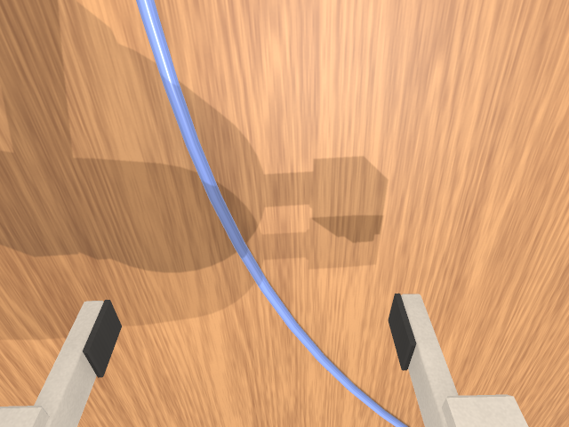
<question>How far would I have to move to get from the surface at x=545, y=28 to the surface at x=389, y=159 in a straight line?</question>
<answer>approx 5.8 centimetres</answer>
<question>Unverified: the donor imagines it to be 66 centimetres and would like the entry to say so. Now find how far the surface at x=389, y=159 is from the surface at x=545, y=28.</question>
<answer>Approximately 5.8 centimetres.</answer>
